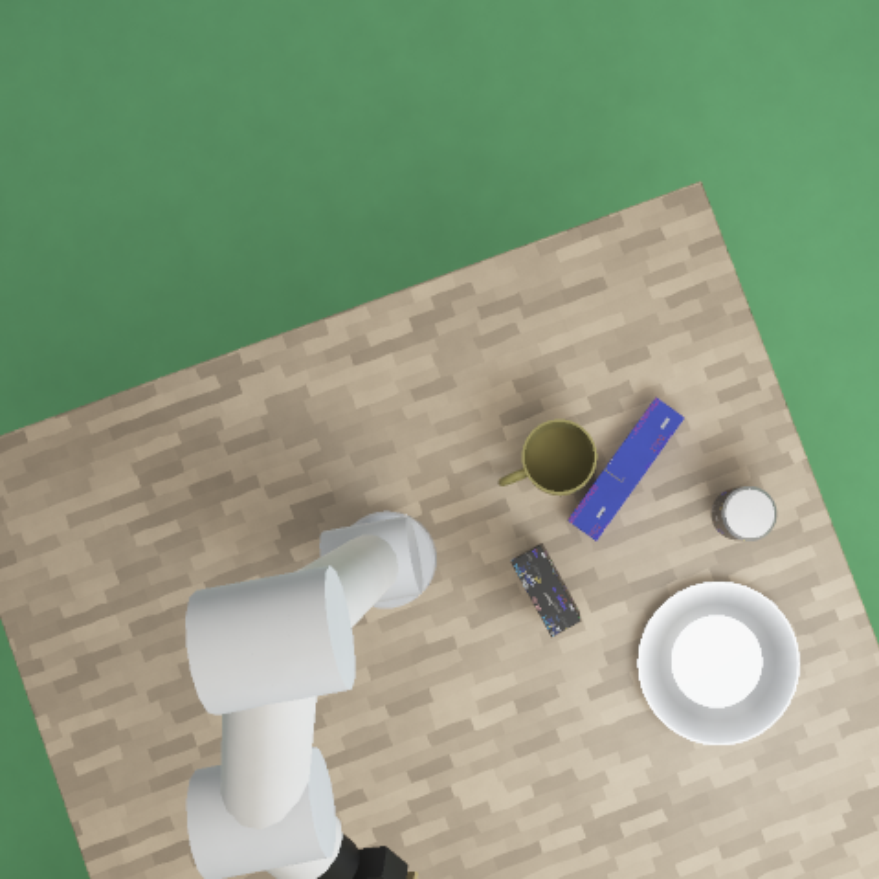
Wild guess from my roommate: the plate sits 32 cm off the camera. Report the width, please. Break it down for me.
Depth ≈ 161.4 cm
Edge pixels: (639, 663), (799, 663)
Span in the image = 799 - 639 = 160 px
Focal length ≈ 1280 px
Actual span = depth * span in the image / focal length = 161.4 * 160 / 1280 = 20.2 cm
